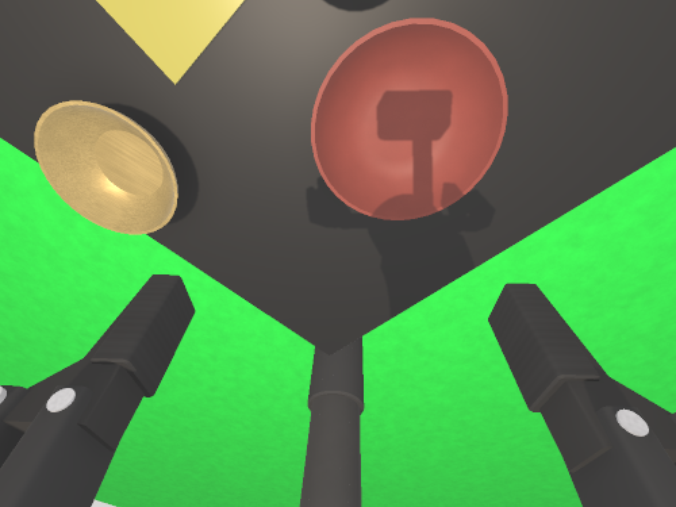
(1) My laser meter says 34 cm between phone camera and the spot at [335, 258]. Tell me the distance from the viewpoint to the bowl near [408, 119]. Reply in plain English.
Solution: It's 25.1 cm away.
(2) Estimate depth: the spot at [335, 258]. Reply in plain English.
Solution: No need to estimate: it's 34 cm.
